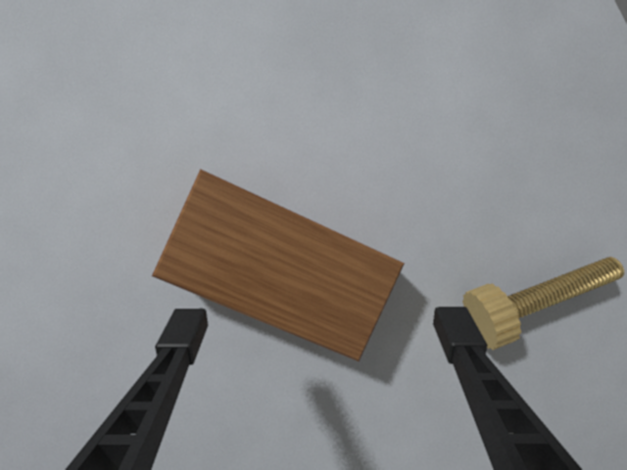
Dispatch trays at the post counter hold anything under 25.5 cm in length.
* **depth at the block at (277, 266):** 17.3 cm.
